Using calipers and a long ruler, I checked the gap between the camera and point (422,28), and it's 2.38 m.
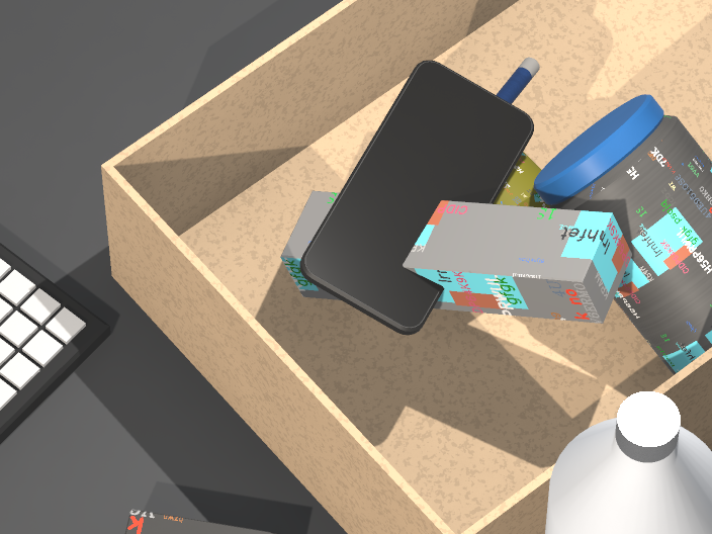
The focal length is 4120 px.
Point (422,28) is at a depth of 2.38 m.
